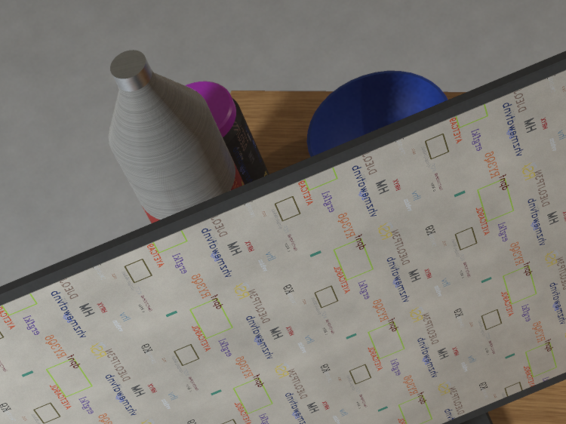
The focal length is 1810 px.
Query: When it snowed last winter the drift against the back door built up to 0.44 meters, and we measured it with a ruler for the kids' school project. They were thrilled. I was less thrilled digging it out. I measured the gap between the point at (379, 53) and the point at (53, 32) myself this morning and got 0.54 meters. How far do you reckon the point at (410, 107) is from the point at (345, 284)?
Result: 0.5 meters
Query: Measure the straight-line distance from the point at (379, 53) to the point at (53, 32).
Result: 0.54 meters
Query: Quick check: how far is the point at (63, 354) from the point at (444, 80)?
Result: 1.42 meters
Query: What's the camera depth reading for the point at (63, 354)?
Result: 1.21 meters
